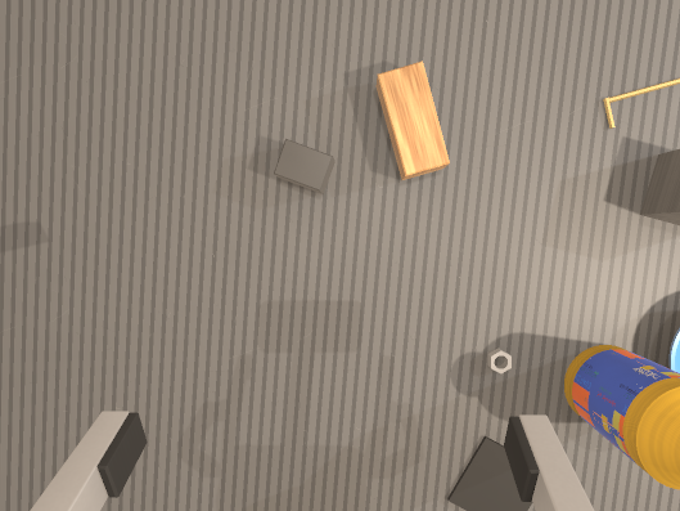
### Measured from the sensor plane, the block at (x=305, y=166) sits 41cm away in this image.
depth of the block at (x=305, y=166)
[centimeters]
41cm

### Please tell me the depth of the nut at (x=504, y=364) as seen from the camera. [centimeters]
44cm

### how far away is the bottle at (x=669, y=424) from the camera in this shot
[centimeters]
31cm

